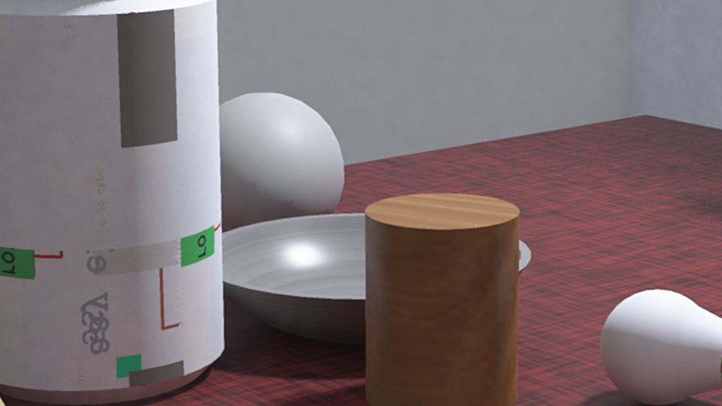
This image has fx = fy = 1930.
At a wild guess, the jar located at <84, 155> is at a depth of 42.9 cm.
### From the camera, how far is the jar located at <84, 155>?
50.6 cm

